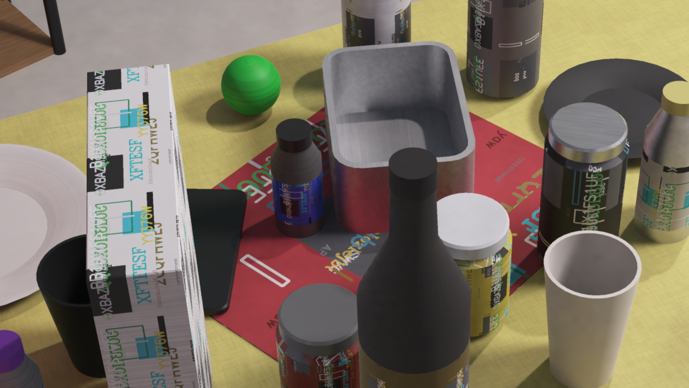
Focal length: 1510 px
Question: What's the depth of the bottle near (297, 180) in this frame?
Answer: 127.1 centimetres

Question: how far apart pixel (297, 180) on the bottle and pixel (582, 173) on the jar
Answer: 24.3 centimetres

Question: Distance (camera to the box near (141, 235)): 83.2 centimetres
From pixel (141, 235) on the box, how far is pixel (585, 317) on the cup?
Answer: 35.7 centimetres

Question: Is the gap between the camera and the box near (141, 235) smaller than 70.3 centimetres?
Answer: no

